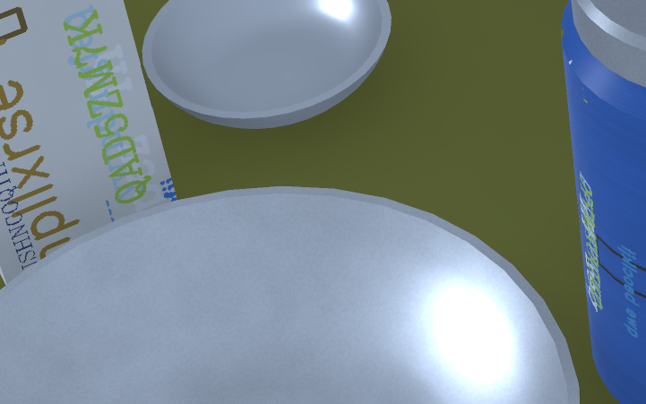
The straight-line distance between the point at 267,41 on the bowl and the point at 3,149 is 13 cm.
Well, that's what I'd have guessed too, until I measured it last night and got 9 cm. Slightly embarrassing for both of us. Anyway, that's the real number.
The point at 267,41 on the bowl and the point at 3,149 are 9 cm apart.
